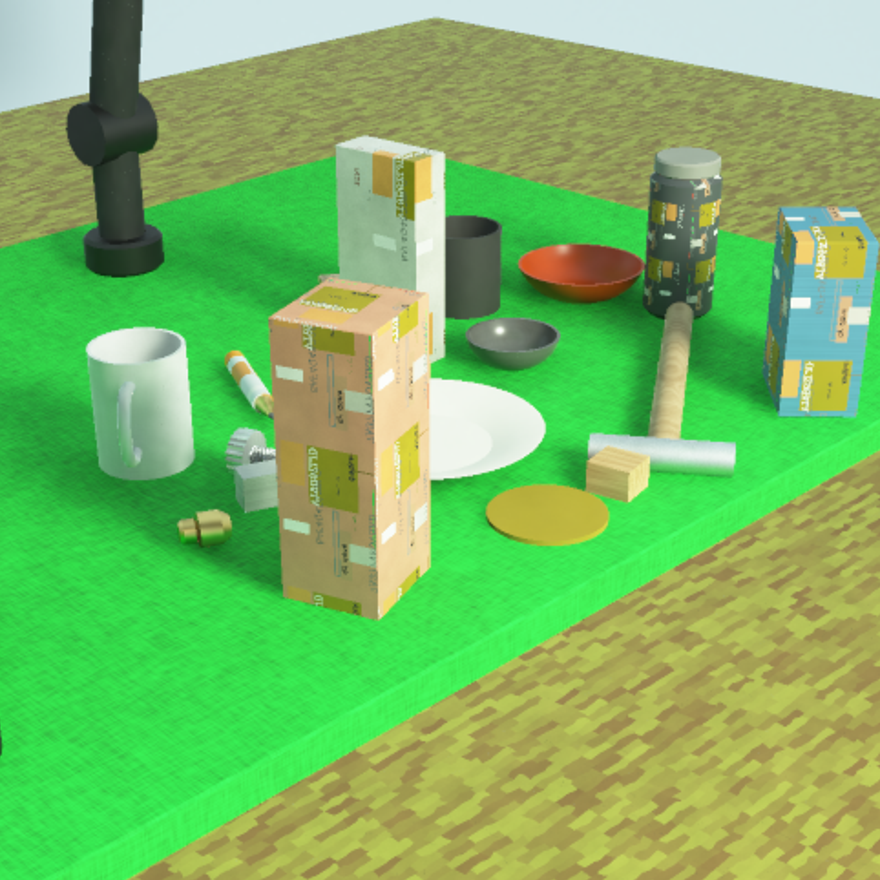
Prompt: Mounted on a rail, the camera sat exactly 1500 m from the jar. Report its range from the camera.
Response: 1500 m can't be right. It looks like about 1505 millimetres.

